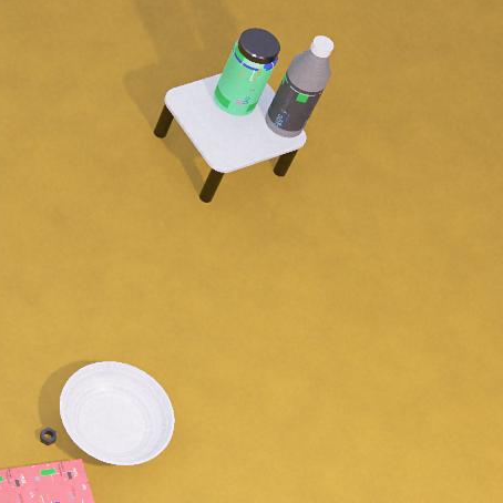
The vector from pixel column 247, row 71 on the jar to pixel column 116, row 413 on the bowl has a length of 1.8 ft.
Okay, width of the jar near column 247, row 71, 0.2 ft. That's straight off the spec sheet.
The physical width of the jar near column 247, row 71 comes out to 0.2 ft.
